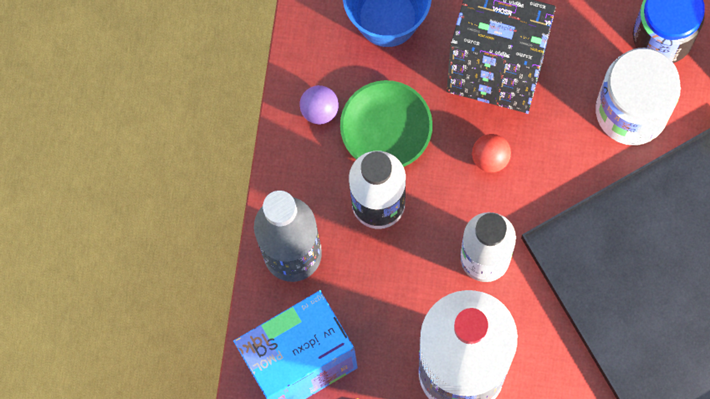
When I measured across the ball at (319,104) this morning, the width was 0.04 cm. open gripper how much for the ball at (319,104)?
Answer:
That 0.04 cm doesn't fit this picture. I'd estimate 0.04 metres.
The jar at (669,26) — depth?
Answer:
approximately 2.07 metres
